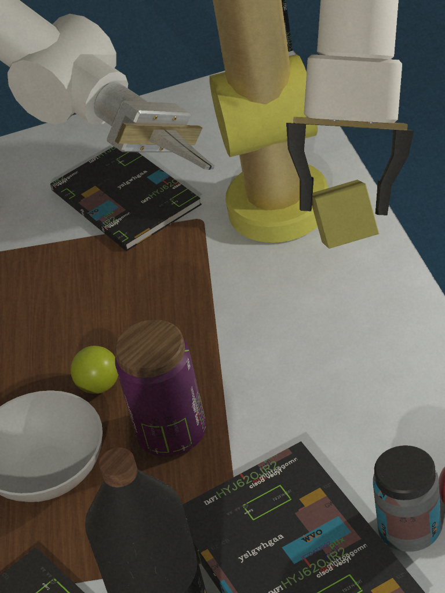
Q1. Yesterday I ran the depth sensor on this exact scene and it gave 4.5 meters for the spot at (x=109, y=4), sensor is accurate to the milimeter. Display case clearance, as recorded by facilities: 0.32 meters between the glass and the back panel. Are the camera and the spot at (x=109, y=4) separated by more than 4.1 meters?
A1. Yes

